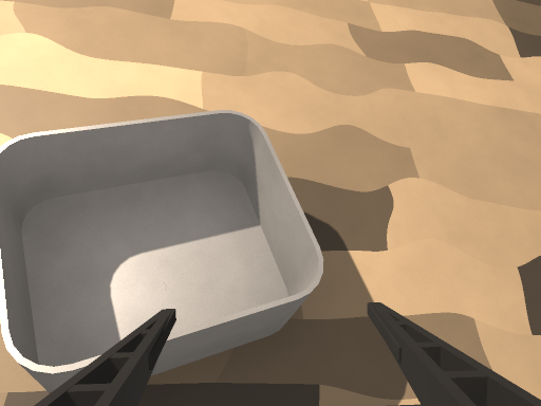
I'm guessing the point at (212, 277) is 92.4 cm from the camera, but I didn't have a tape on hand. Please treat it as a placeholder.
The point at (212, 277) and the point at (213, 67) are 17.9 cm apart.
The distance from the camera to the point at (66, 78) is 30.7 cm.
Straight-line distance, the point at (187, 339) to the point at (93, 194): 12.1 cm.
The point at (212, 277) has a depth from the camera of 25 cm.
